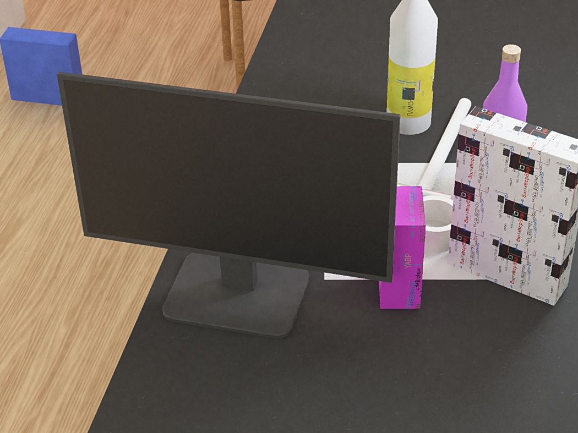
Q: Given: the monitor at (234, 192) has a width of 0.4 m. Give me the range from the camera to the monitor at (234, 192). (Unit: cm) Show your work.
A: True size = 40.0 cm (given)
Opposite edges: (77, 193), (394, 233)
Size in the image = sqrt((394 - 77)^2 + (233 - 193)^2) = 320 px
Focal length ≈ 1220 px
Distance = focal length * true size / size in the image = 1220 * 40.0 / 320 = 152.5 cm
